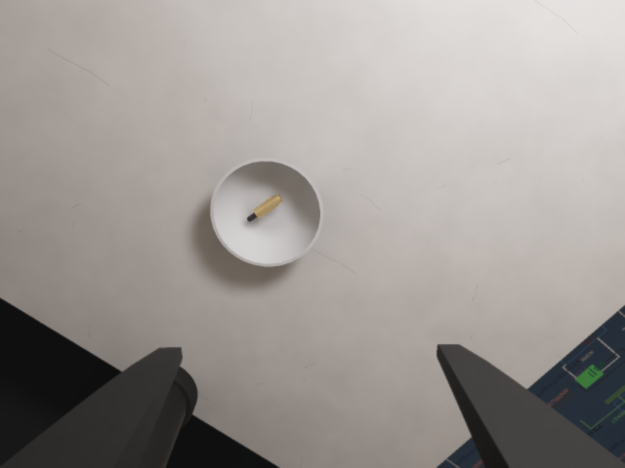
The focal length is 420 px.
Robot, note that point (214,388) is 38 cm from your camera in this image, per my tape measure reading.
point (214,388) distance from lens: 38 cm
